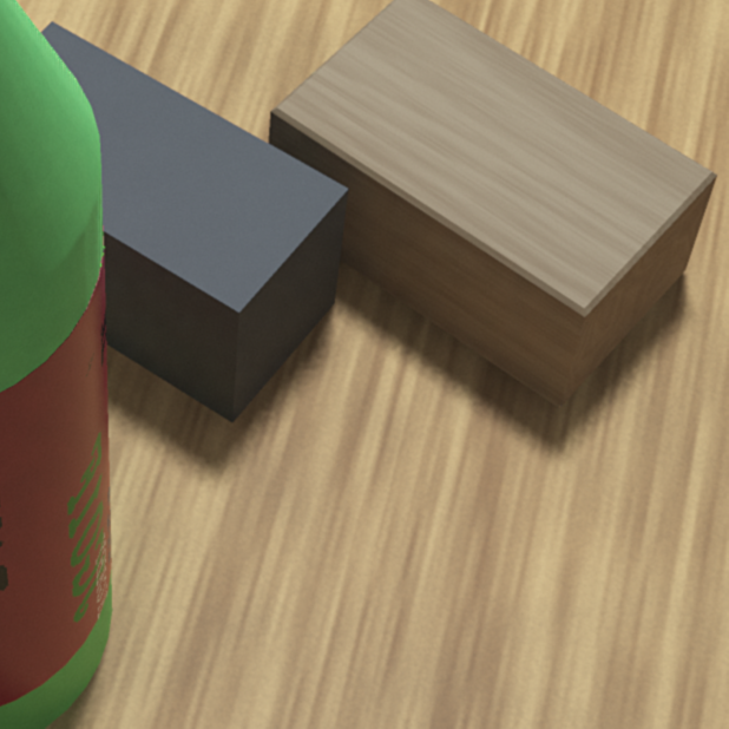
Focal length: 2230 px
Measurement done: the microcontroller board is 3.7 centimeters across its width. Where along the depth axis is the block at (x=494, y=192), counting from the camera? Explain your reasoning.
Physical size ≈ 4.5 cm
Edges: (403, 301), (554, 77)
Size in pixels = √((554 − 403)² + (301 − 77)²) = 270 px
Depth = focal length × physical size / size in pixels = 2230 × 4.5 / 270 = 37.2 cm
